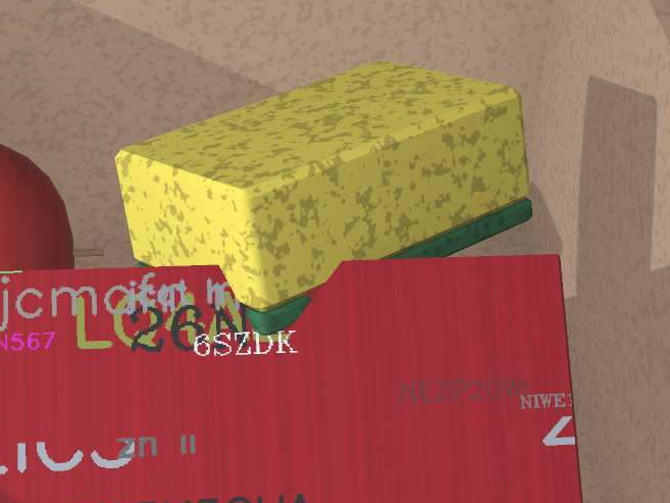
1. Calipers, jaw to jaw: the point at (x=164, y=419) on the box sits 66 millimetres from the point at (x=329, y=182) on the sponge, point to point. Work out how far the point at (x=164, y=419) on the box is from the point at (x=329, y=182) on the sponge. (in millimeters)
66 millimetres.
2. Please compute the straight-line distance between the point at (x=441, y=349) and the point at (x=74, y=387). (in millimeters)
84 millimetres.
